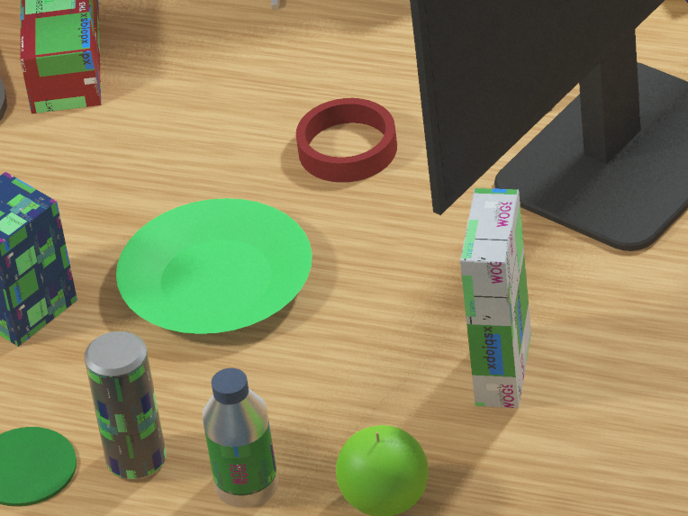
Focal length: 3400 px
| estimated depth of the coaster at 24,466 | 2.94 m |
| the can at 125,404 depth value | 2.85 m |
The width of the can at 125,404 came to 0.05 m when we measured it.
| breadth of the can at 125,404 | 0.05 m |
